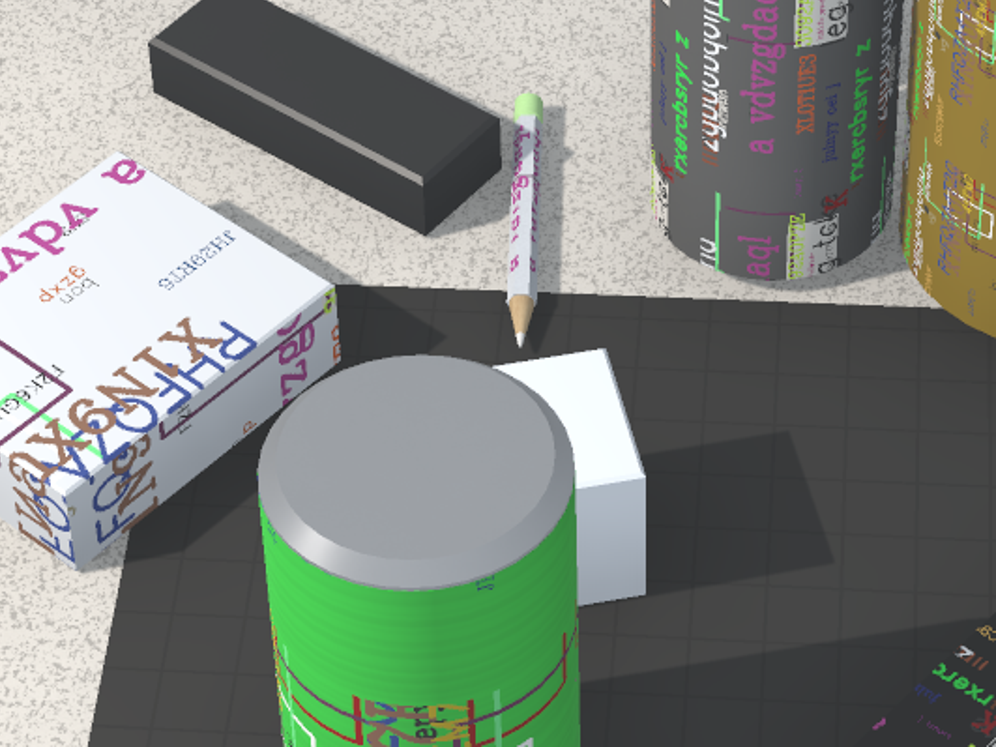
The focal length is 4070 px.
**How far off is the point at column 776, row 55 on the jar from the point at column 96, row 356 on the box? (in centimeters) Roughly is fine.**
Approx. 18 centimeters.

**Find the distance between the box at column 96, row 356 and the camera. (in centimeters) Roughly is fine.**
Approx. 100 centimeters.

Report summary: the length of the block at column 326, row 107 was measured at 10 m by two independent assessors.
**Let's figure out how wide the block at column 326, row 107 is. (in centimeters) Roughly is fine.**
Approx. 4 centimeters.

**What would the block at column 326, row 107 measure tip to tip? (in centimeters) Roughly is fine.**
About 10 centimeters, going by the photo. Is 10 m a typo?

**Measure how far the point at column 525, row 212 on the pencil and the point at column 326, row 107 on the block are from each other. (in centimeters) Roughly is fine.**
Approx. 6 centimeters.

